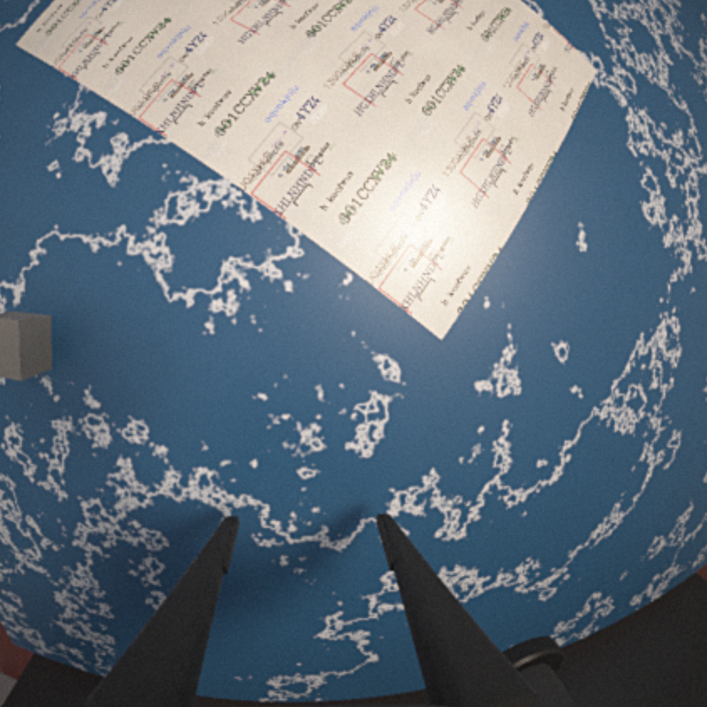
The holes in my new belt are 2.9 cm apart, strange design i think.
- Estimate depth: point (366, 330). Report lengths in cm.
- Roughly 17 cm.
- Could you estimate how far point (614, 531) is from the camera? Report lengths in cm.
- 23.2 cm or so.
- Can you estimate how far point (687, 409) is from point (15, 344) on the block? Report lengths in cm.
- Straight line: 42.7 cm.
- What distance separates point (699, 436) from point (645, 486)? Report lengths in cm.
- Around 7.9 cm.
